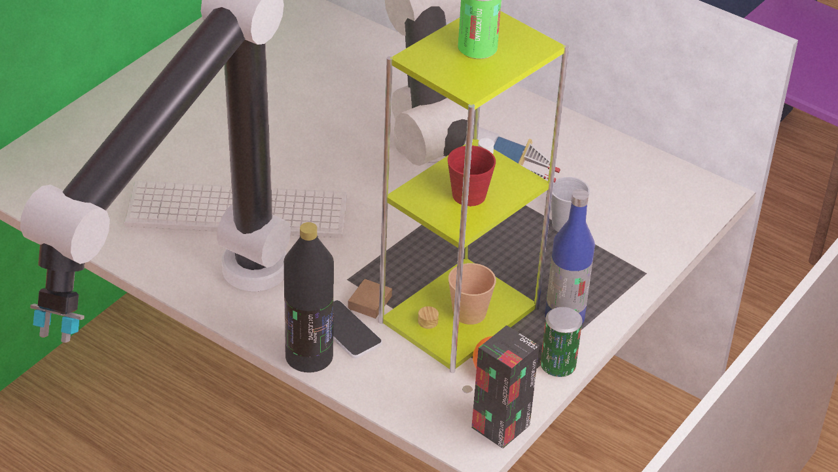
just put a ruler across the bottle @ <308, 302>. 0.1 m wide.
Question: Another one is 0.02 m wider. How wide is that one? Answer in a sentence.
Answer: That comes to 0.12 m.

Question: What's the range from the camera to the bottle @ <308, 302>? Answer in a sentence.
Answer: The camera is 3.51 m from the bottle @ <308, 302>.

